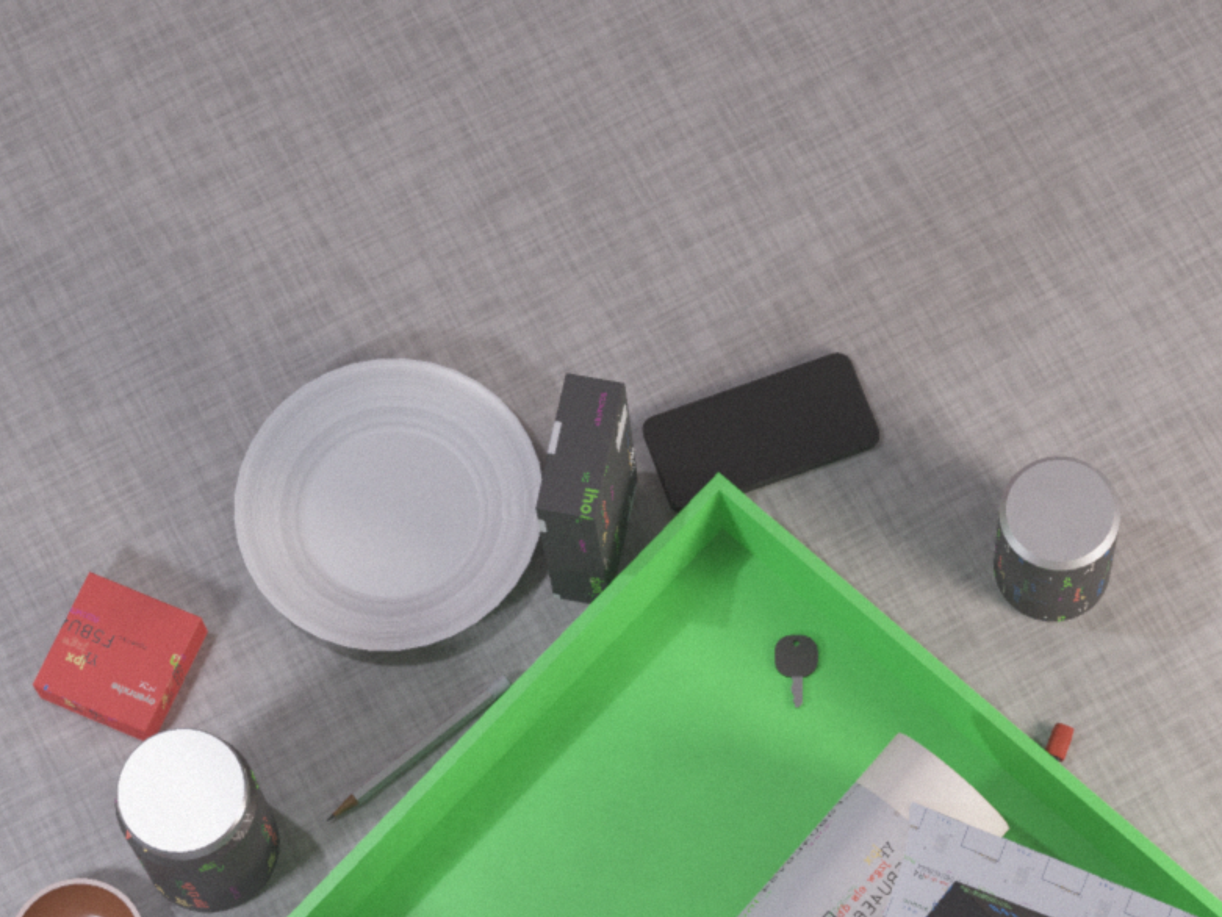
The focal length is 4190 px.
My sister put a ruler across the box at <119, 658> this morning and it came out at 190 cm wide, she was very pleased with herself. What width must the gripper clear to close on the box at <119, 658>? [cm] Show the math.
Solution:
190 cm can't be right, so I'll go by the picture.
Distance from the camera ~ 264.6 cm
Edges: (61, 627), (178, 686)
Apparent size = sqrt((178 - 61)**2 + (686 - 627)**2) = 131 px
Actual size = distance from the camera * apparent size / focal length = 264.6 * 131 / 4190 = 8.3 cm
